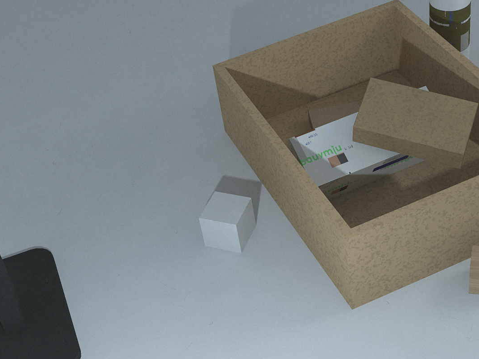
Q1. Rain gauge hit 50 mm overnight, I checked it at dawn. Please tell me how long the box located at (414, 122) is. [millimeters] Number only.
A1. 142

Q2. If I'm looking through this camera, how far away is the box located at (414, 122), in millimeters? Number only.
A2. 1186

